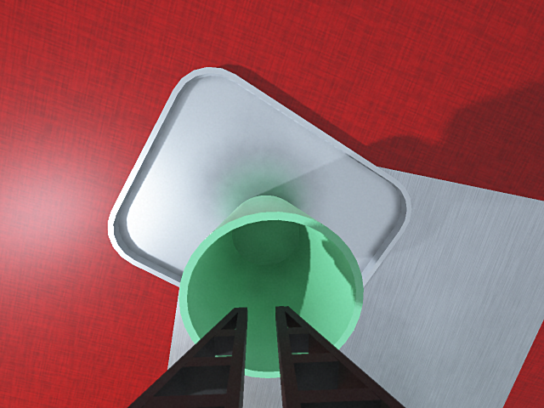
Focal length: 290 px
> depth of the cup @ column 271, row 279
about 17.5 cm
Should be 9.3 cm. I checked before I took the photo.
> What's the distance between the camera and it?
9.3 cm
